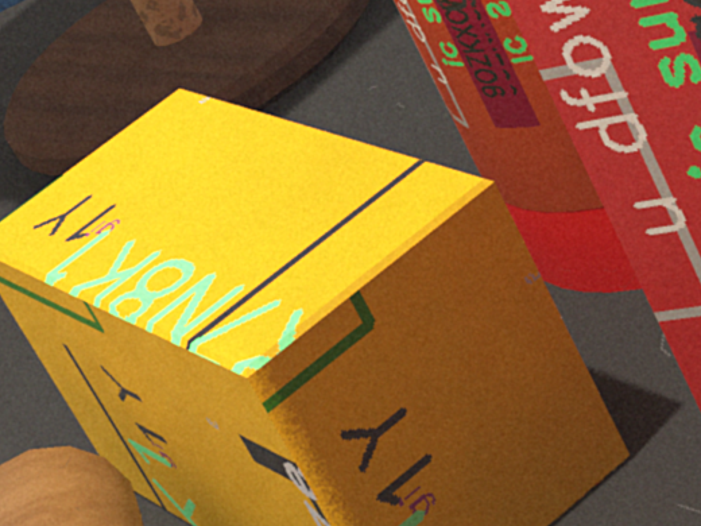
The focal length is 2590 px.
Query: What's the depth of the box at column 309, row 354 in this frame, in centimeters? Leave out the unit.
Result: 31.3
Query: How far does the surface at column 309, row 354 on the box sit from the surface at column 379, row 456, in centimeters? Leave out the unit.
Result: 1.8
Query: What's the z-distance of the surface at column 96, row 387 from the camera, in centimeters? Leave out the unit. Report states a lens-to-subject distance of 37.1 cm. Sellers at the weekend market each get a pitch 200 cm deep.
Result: 37.1
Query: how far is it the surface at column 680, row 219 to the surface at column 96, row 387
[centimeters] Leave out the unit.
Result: 10.9
